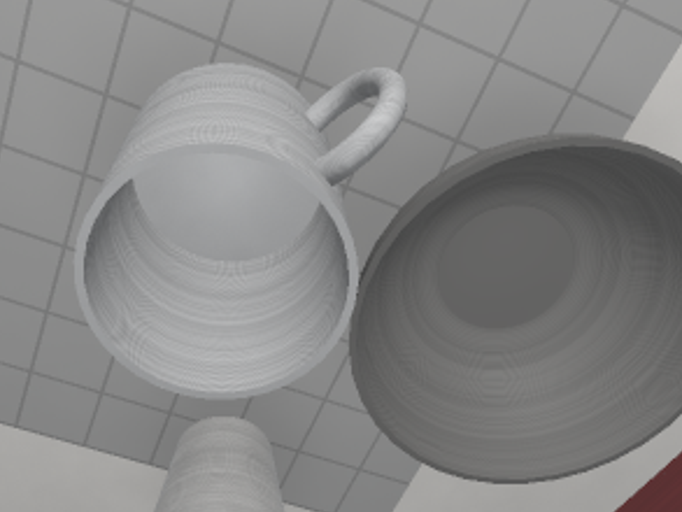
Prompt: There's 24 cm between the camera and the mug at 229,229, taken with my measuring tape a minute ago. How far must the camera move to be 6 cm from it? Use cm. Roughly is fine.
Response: 18

